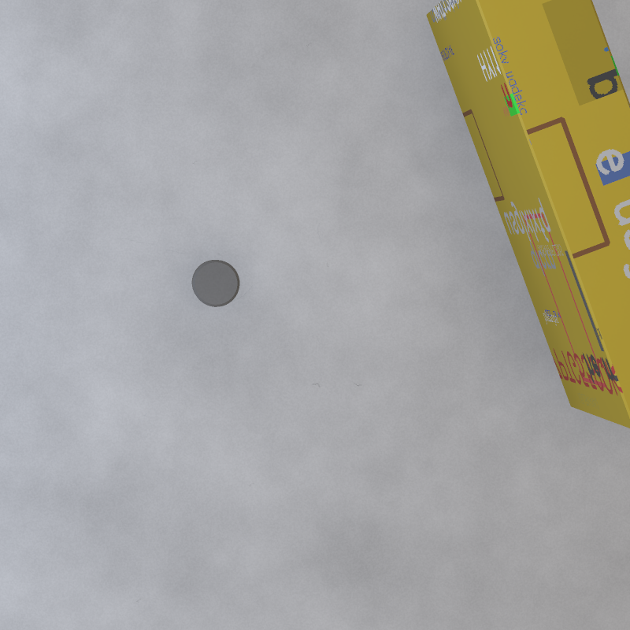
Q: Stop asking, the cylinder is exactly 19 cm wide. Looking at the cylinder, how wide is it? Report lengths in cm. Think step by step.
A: 19 cm can't be right, so I'll go by the picture.
Distance ≈ 68.4 cm
Edge pixels: (192, 283), (239, 283)
Apparent span = 239 − 192 = 47 px
Focal length ≈ 1680 px
Physical span = distance × apparent span ÷ focal length = 68.4 × 47 ÷ 1680 = 1.9 cm
